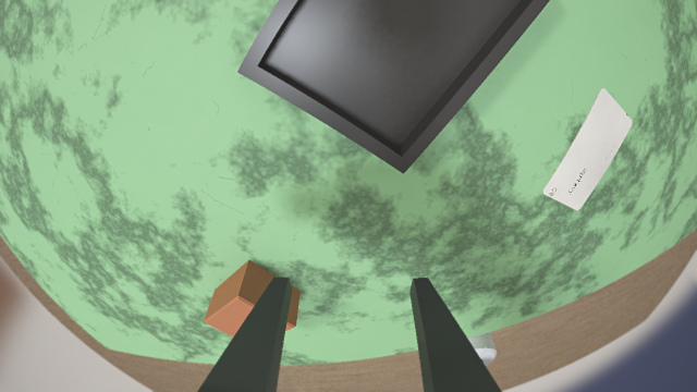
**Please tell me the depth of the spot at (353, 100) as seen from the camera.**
13 cm

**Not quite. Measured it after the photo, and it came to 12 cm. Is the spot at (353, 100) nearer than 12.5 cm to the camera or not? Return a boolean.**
true

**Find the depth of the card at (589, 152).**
13.5 cm

